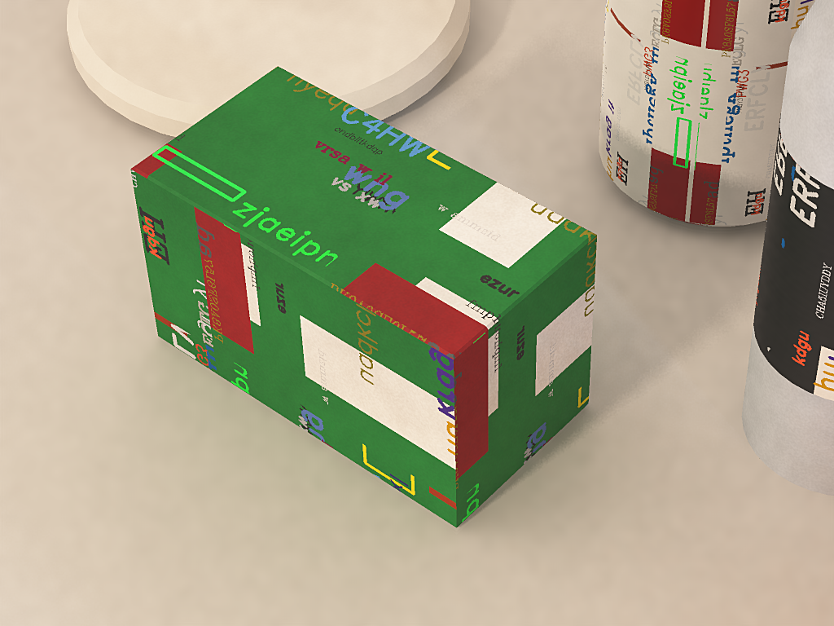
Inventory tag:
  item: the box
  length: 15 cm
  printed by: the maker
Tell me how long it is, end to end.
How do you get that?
Real size ≈ 15.0 cm, as given
So the length is 15.0 cm.
